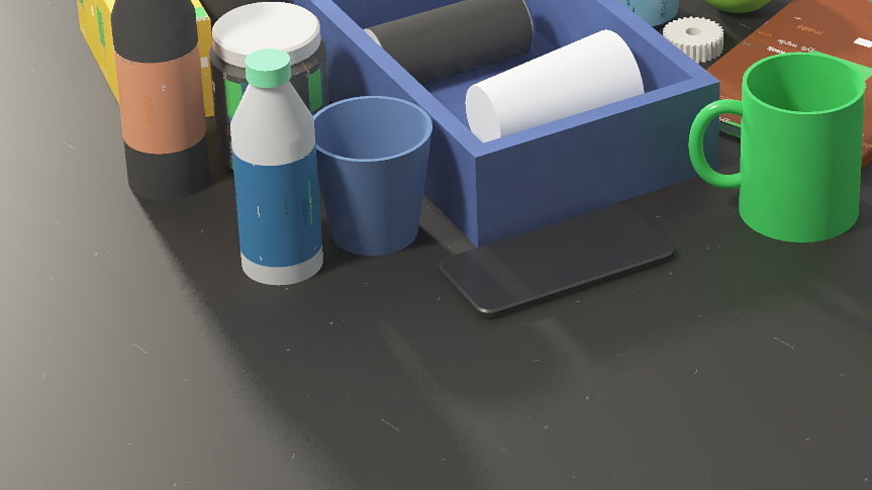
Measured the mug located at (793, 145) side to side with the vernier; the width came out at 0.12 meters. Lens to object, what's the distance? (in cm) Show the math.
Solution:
Actual span: about 12.0 cm (as stated)
Opposite edges: (689, 141), (861, 150)
Span in the image = sqrt((861 - 689)^2 + (150 - 141)^2) = 172 px
Focal length: about 2770 px
Distance = focal length * actual span / span in the image = 2770 * 12.0 / 172 = 193.3 cm
